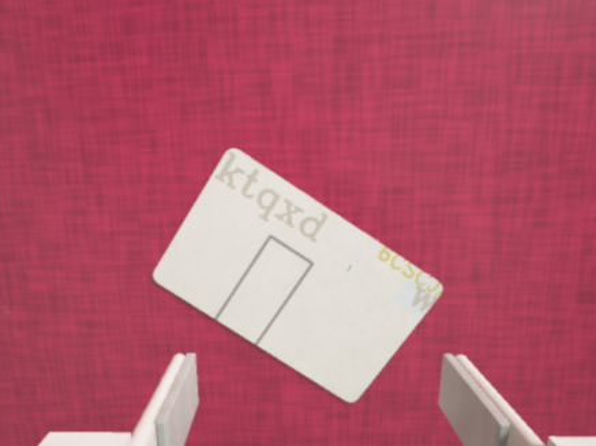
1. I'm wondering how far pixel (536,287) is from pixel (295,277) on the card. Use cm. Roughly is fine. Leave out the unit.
8
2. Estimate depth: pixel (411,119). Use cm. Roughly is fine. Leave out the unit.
12
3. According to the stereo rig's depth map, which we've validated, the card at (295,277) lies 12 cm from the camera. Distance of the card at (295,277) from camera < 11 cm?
No.
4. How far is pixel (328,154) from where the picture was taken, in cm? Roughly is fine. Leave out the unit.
12
